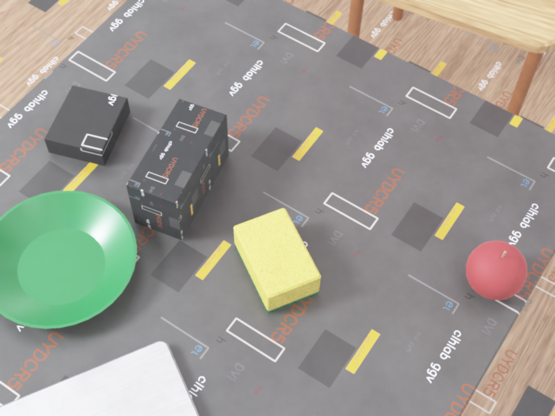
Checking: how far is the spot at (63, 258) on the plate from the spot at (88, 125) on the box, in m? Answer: 0.16 m
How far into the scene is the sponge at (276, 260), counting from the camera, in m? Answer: 0.886 m
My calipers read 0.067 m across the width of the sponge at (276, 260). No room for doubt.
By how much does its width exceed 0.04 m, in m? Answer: 0.027 m
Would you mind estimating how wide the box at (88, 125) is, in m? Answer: 0.077 m
